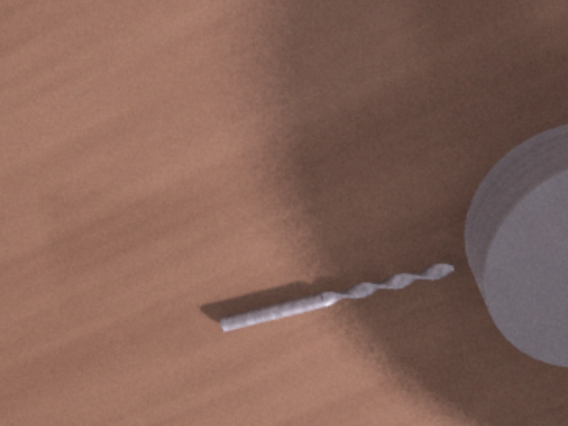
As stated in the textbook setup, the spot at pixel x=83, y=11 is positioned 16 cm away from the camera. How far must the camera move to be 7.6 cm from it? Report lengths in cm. 8.4 cm.
